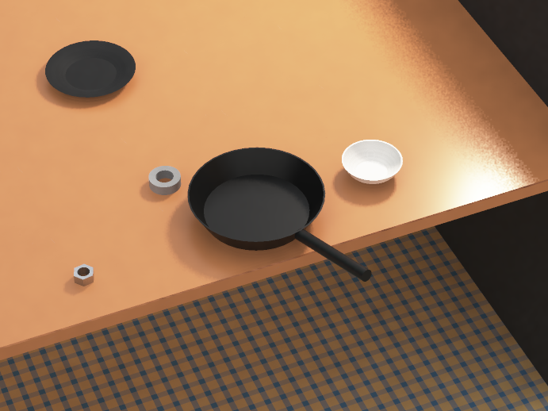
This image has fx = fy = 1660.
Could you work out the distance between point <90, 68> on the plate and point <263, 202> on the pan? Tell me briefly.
From point <90, 68> on the plate to point <263, 202> on the pan it is 0.5 m.
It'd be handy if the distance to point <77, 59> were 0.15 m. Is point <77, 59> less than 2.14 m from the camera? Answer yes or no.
No
